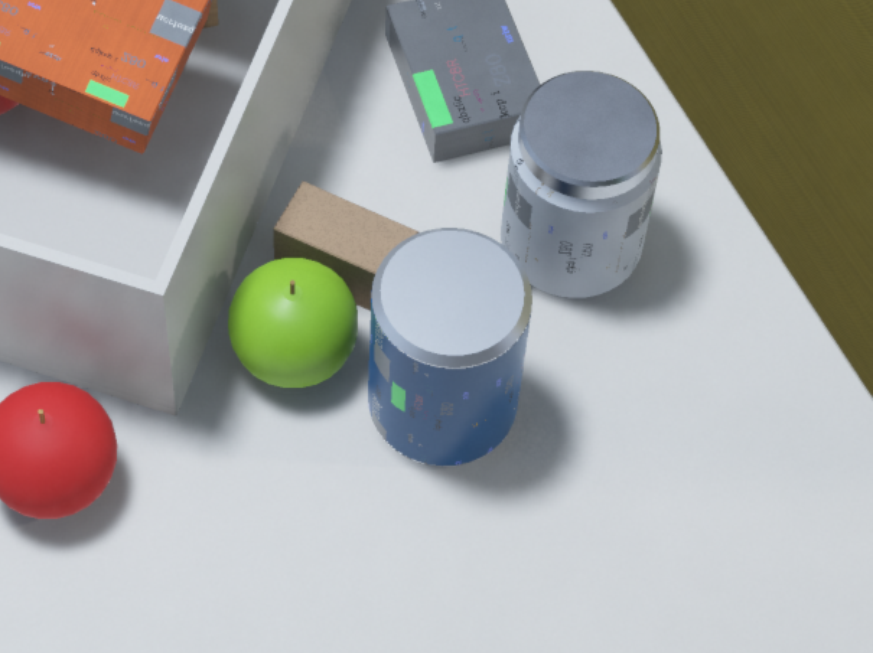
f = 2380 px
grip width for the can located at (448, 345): 7.2 centimeters.
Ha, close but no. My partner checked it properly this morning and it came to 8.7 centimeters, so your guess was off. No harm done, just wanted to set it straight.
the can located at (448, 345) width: 8.7 centimeters.
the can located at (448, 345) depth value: 130 centimeters.
